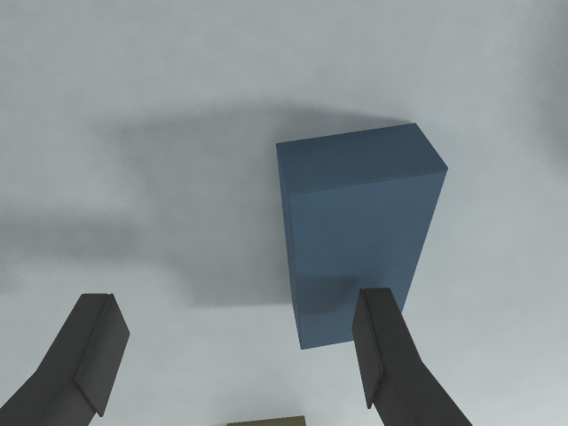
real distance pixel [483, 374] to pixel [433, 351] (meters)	0.07
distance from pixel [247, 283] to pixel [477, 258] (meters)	0.09
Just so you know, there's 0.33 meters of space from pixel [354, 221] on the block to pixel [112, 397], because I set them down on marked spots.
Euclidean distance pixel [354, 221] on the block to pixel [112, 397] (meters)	0.33
